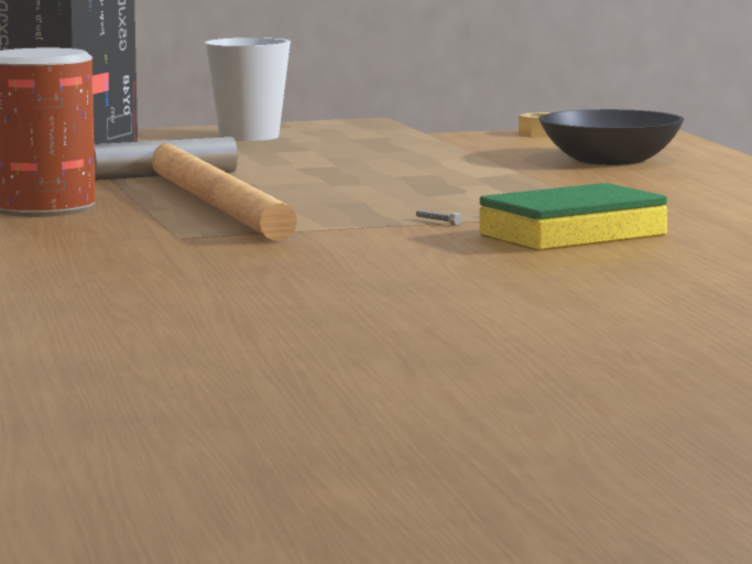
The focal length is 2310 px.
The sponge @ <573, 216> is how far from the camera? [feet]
4.8 ft
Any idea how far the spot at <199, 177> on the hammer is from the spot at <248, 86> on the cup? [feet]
1.1 ft
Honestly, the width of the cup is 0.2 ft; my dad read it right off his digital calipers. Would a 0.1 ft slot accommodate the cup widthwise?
No
